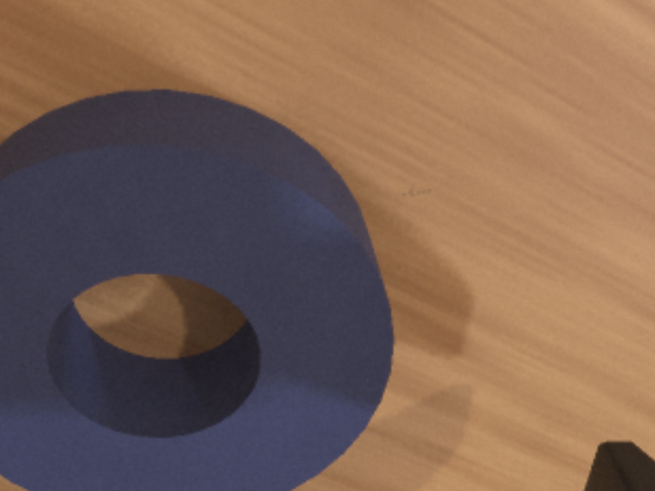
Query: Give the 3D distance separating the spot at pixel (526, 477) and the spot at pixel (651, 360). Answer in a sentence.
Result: A string stretched from the spot at pixel (526, 477) to the spot at pixel (651, 360) would measure 1.4 inches.
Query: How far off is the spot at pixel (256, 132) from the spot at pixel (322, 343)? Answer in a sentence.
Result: Between the spot at pixel (322, 343) and the spot at pixel (256, 132), the distance is 1.3 inches.
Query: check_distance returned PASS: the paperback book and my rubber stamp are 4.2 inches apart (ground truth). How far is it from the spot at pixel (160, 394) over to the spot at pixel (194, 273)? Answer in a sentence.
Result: A string stretched from the spot at pixel (160, 394) to the spot at pixel (194, 273) would measure 1.3 inches.
